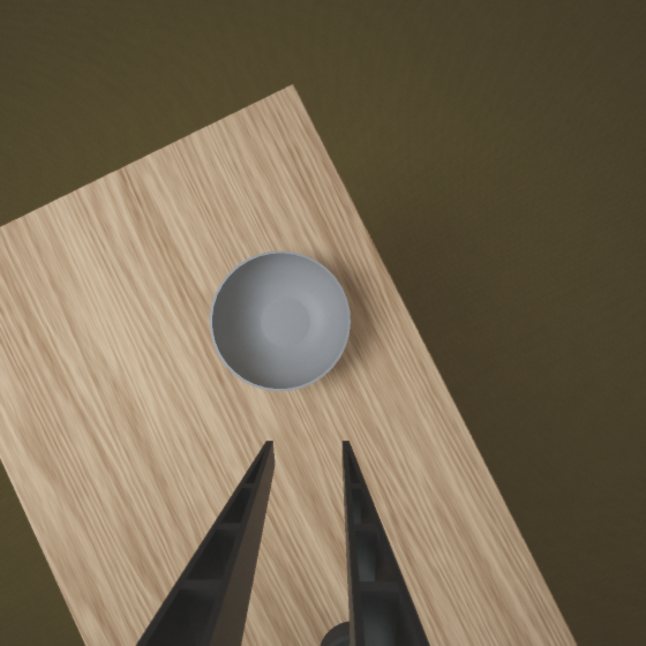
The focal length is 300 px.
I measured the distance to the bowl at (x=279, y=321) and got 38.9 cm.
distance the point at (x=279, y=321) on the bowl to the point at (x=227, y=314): 6.5 cm
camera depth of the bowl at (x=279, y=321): 38.9 cm
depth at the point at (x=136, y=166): 40 cm
